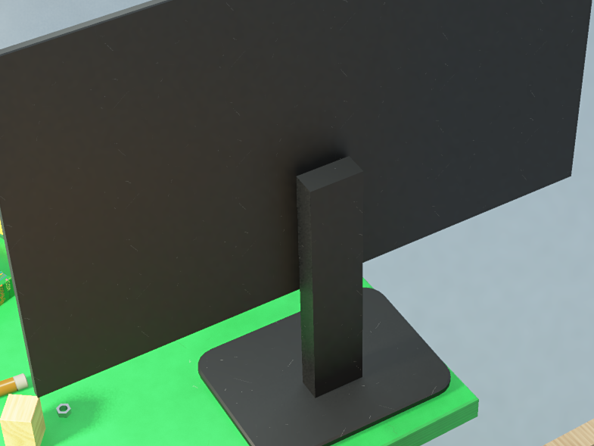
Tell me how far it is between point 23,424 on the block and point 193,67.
0.4 m.
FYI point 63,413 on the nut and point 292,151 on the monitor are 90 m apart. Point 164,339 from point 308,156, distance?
0.2 m.
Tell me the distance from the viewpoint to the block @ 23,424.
1.5 m.
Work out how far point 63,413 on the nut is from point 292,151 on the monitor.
It looks closer to 0.4 m, so I'd double-check that 90 m.
